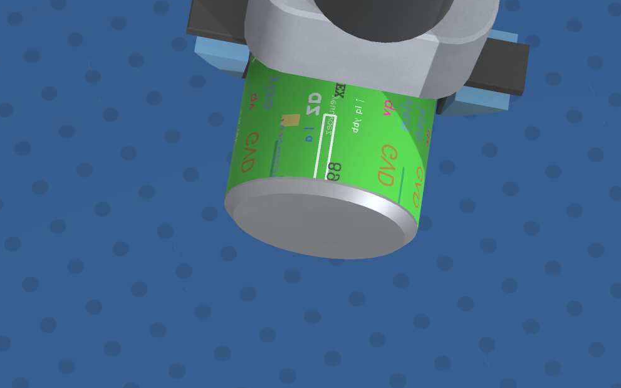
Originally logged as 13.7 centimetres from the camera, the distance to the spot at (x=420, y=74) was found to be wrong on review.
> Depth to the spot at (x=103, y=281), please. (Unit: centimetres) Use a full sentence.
Along the camera's viewing axis, the spot at (x=103, y=281) is 207.2 centimetres out.
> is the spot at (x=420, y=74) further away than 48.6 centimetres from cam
yes
